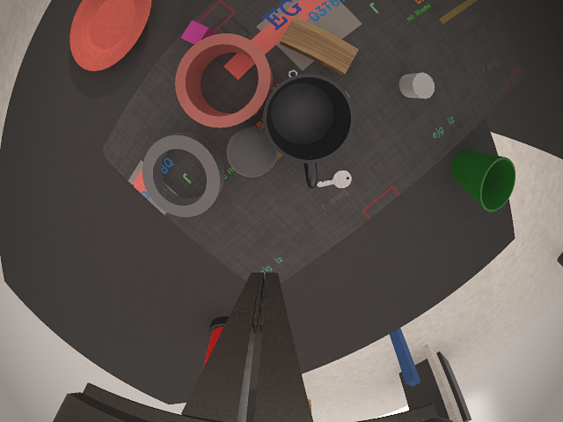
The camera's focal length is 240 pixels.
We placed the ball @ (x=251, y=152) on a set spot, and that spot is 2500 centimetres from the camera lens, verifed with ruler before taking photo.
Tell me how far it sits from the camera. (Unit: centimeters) That 2500 centimetres doesn't fit this picture. I'd estimate 23.3 centimetres.
